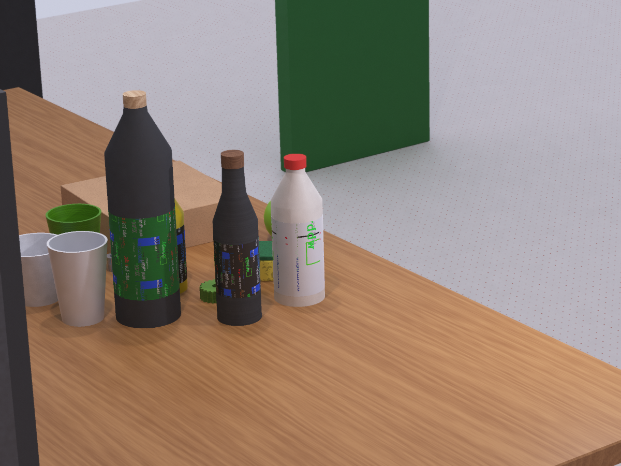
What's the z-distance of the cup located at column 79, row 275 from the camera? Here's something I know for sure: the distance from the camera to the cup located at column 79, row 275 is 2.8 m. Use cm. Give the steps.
Distance = 280.0 cm (from the question)
There's nothing to calculate: the depth is 280.0 cm.
